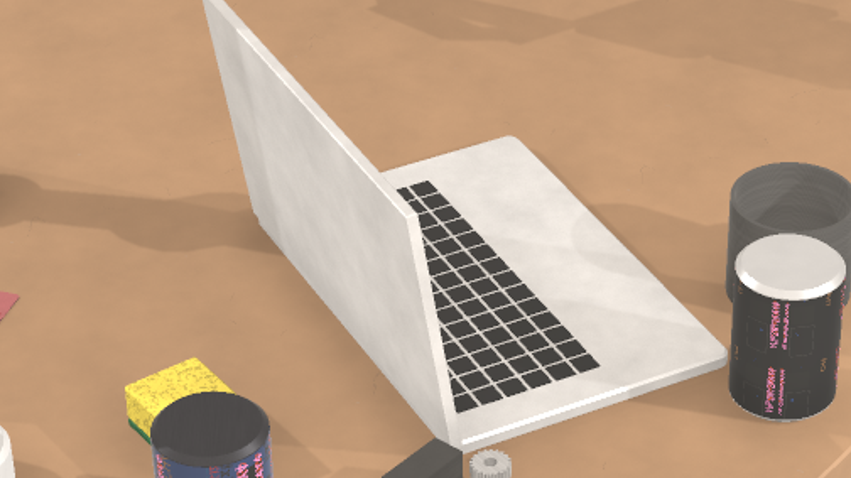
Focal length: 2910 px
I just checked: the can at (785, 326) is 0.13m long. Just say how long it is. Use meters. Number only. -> 0.13
